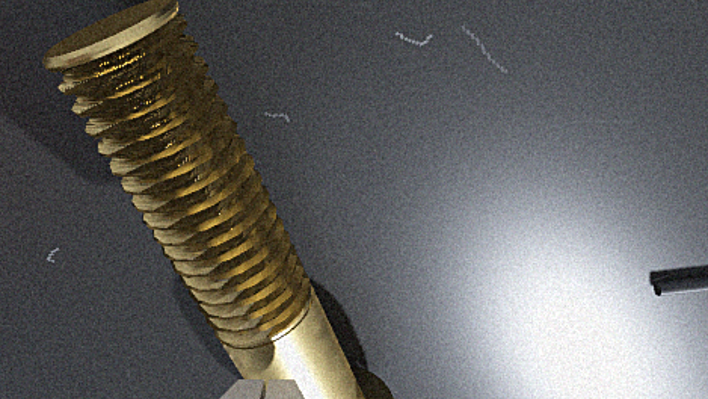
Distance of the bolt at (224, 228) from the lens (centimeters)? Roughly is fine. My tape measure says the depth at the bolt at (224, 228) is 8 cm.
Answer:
8
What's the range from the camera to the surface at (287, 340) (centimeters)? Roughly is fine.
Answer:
9
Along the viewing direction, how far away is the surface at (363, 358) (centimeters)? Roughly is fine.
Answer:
13
